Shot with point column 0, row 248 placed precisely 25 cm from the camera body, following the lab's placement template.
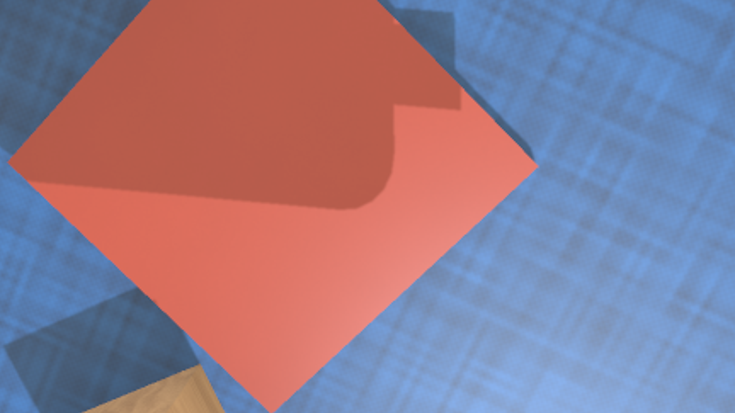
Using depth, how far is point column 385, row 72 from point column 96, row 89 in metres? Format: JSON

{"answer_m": 0.08}

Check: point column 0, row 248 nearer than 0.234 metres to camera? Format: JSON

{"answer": false}

